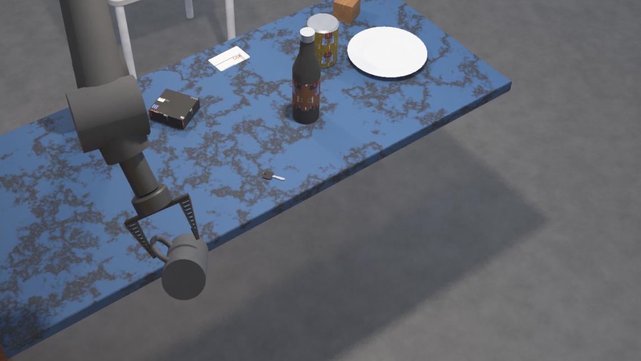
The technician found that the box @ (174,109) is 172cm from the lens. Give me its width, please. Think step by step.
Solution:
Depth = 172.0 cm (given)
Edges: (155, 102), (194, 115)
Size in the image = √((194 - 155)² + (115 - 102)²) = 41 px
Focal length ≈ 780 px
True size = depth × size in the image / focal length = 172.0 × 41 / 780 = 9.0 cm
